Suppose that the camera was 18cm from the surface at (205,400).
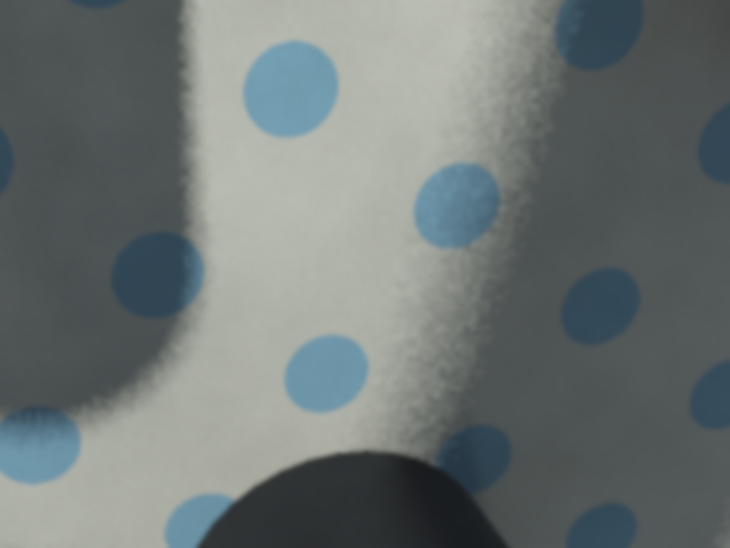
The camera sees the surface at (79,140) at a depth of 15.7cm.
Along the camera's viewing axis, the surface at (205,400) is 18cm out.
